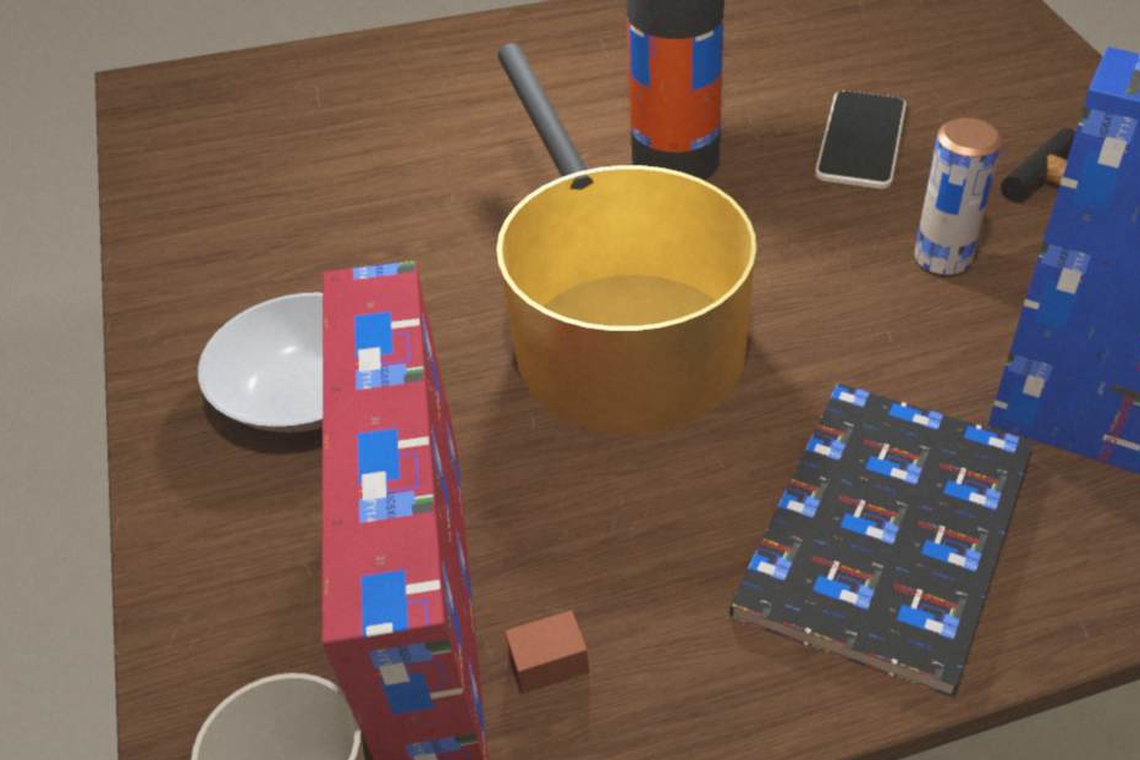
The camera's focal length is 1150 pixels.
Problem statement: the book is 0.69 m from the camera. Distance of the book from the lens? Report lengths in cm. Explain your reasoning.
Depth ~ 69.0 cm (from the question)
Answer: 69.0 cm
